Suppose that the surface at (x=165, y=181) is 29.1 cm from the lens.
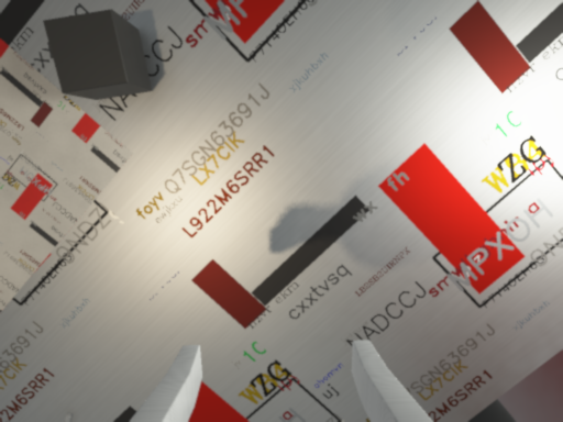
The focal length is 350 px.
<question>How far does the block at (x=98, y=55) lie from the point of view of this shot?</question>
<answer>22.8 cm from the camera.</answer>
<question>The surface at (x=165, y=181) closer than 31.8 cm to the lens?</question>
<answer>yes</answer>
